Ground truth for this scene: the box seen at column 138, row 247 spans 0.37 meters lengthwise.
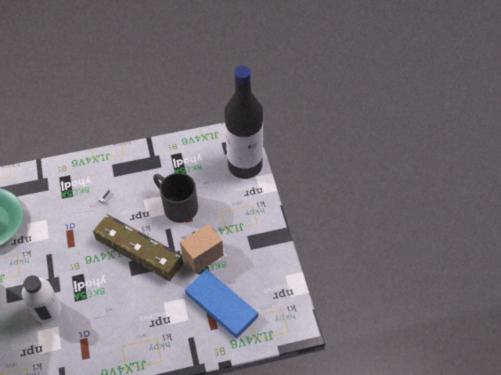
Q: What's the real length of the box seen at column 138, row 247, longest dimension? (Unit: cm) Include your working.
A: Actual size ≈ 37.0 cm (your figure)
No estimate is needed, so the answer is 37.0 cm.
